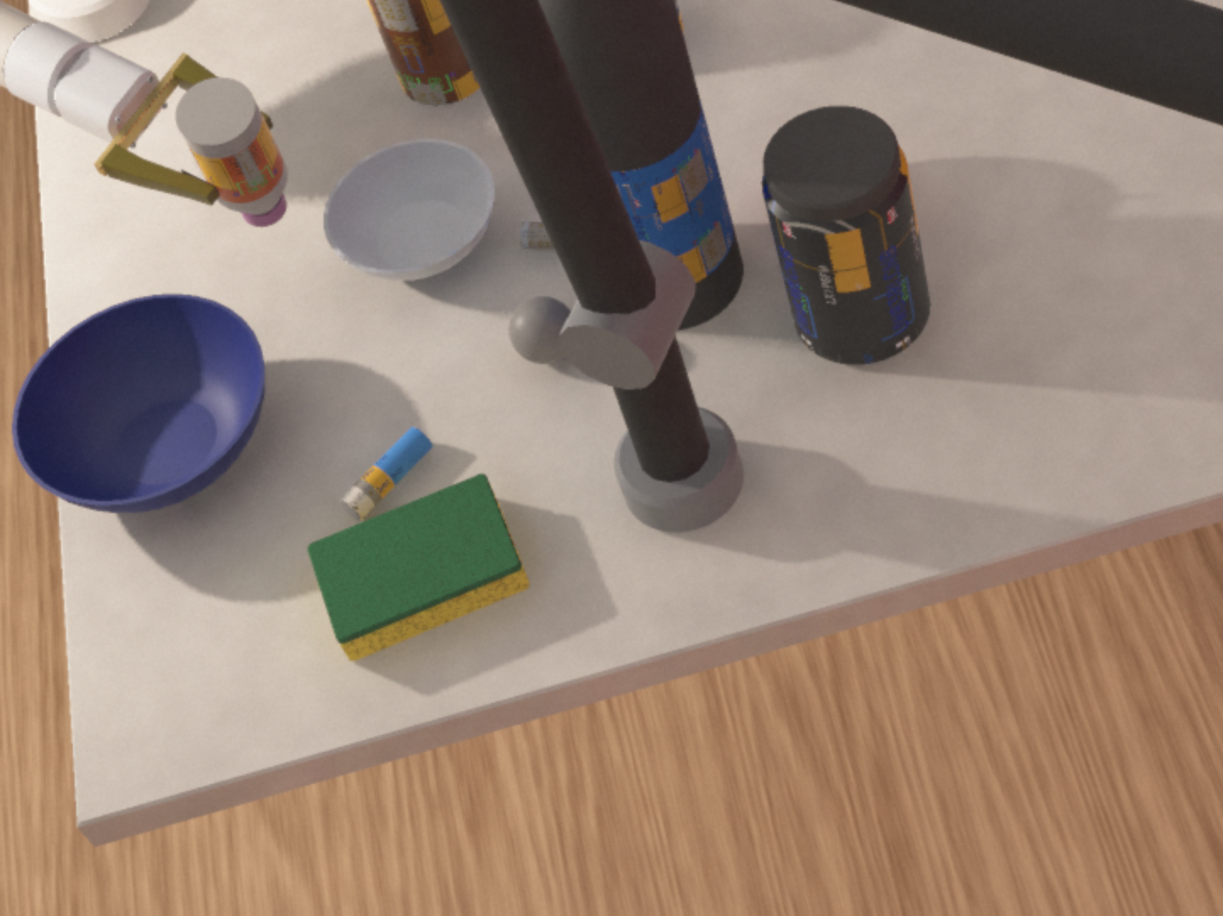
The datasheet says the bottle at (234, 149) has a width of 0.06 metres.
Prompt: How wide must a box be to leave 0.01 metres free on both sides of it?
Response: 0.08 metres

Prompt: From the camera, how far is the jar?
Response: 1.74 metres

